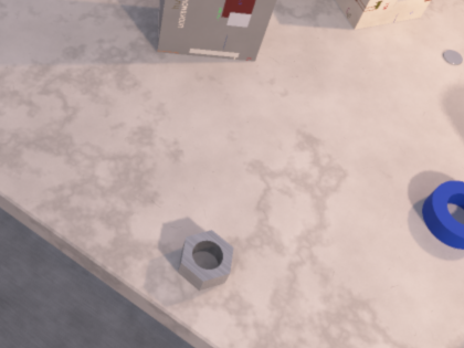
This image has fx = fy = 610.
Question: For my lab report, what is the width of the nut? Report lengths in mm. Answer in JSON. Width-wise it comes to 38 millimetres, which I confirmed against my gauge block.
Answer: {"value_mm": 38}

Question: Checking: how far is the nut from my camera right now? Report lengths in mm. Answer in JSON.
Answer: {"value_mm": 492}

